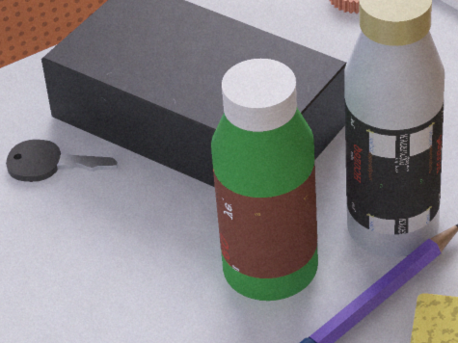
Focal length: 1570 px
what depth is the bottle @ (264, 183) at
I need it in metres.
0.643 m
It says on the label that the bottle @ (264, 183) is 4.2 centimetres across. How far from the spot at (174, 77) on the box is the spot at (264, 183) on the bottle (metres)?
0.12 m
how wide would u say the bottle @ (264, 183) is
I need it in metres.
0.042 m
